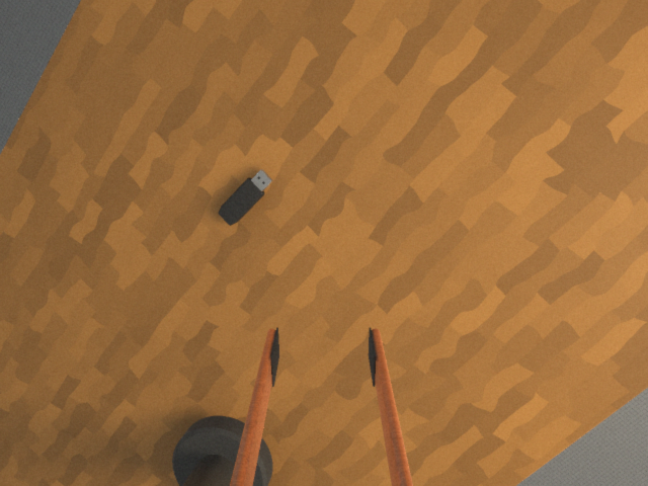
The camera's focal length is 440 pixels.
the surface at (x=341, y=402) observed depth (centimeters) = 36.9
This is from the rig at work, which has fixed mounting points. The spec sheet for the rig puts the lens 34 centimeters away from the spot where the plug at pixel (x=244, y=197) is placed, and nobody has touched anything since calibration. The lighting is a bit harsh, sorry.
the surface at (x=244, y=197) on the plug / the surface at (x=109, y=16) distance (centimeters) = 17.2
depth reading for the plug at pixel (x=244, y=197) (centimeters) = 34
